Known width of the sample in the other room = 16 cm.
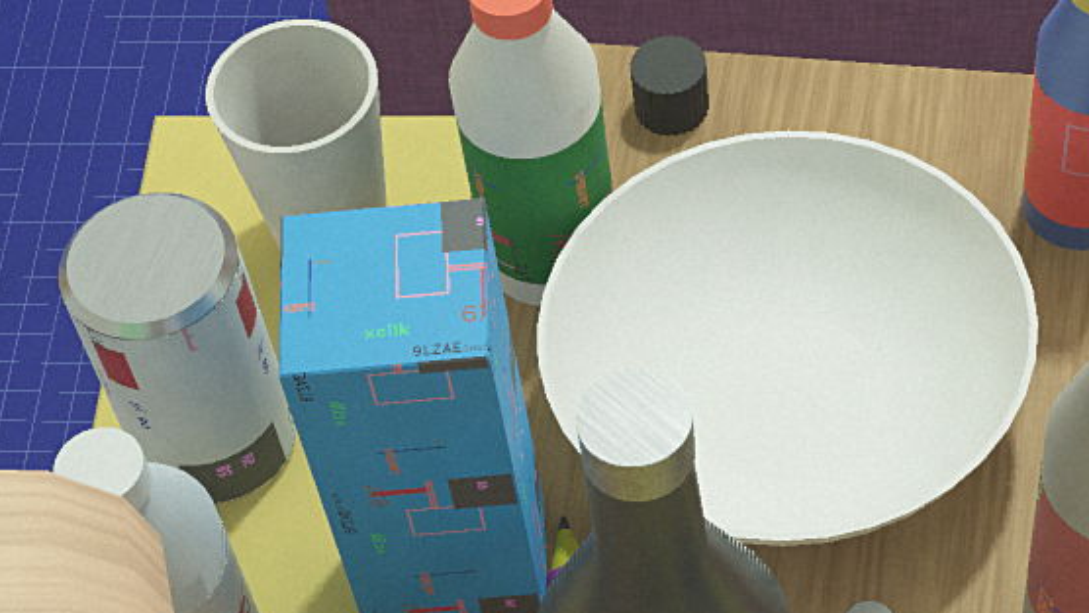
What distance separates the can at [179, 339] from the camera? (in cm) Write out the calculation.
Actual span ≈ 6.4 cm
Edge pixels: (98, 377), (263, 321)
Span in the image = √((263 − 98)² + (377 − 321)²) = 174 px
Focal length ≈ 2520 px
Distance = focal length × actual span / span in the image = 2520 × 6.4 / 174 = 92.7 cm
